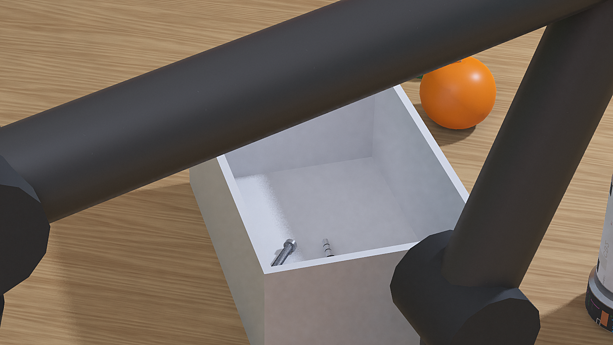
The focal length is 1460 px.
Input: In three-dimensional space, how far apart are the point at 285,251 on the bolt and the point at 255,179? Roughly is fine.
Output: 13 cm
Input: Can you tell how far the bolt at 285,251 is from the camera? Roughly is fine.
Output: 137 cm
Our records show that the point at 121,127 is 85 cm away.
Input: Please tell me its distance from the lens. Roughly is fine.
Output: 85 cm
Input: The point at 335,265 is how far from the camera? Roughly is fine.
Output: 120 cm
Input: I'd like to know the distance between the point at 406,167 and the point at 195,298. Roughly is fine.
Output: 24 cm
